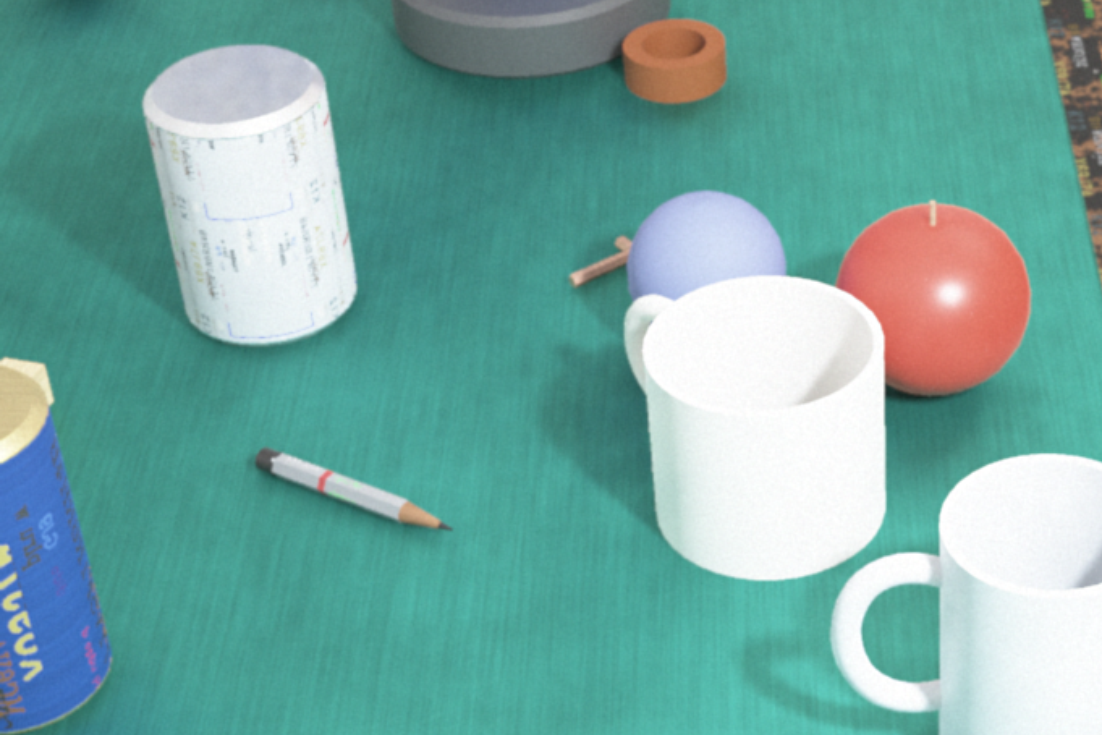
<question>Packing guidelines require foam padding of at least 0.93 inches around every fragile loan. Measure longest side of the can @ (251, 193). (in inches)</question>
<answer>Approximately 5 inches.</answer>
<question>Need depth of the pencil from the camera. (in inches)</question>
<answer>Approximately 39.4 inches.</answer>
